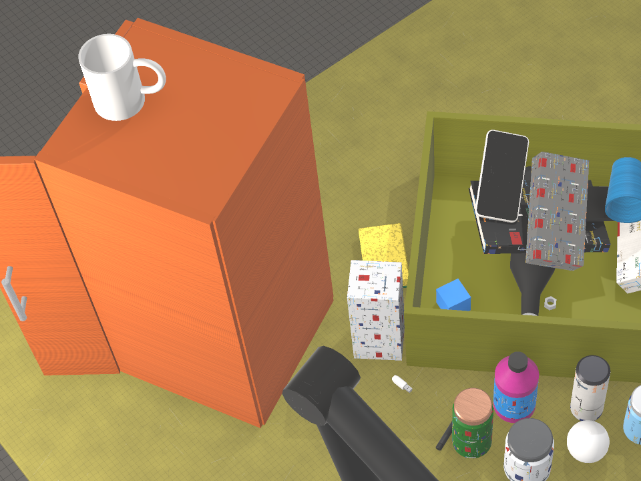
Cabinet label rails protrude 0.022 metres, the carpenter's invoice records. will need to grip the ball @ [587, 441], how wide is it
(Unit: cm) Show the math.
Distance ≈ 221.7 cm
Opposite edges: (567, 441), (609, 441)
Size in pixels = 609 - 567 = 42 px
Focal length ≈ 1430 px
Real size = distance × size in pixels / focal length = 221.7 × 42 / 1430 = 6.5 cm
